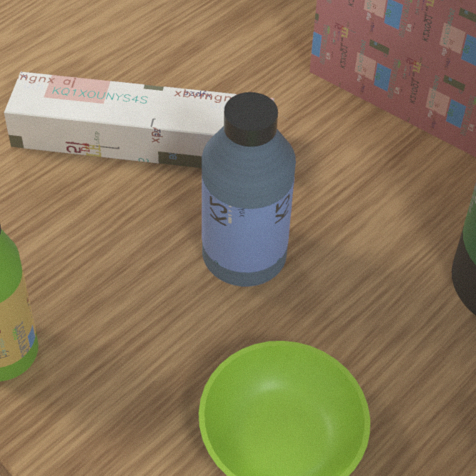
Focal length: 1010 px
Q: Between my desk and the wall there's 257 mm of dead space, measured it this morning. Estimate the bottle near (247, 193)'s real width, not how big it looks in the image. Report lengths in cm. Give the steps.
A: Depth ≈ 58.5 cm
Endpoints: (201, 187), (292, 191)
Size in pixels = √((292 - 201)² + (191 - 187)²) = 91 px
Real size = depth · size in pixels / focal length = 58.5 · 91 / 1010 = 5.3 cm
